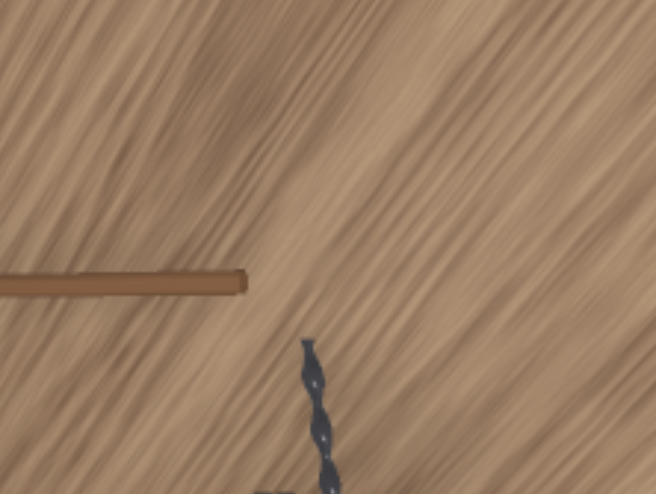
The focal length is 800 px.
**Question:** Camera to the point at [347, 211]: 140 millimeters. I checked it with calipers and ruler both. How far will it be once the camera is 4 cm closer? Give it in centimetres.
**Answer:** 10

